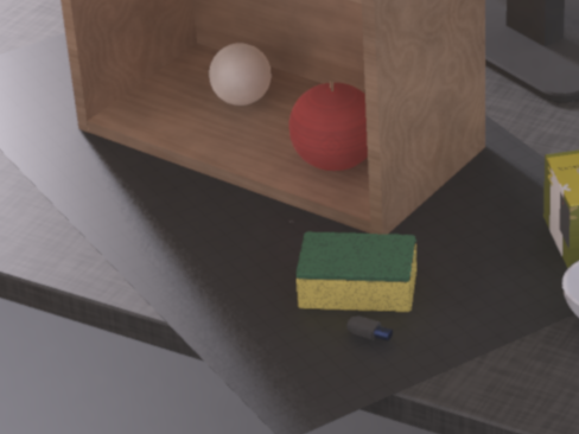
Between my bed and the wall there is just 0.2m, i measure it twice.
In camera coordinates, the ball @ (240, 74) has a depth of 1.9m.
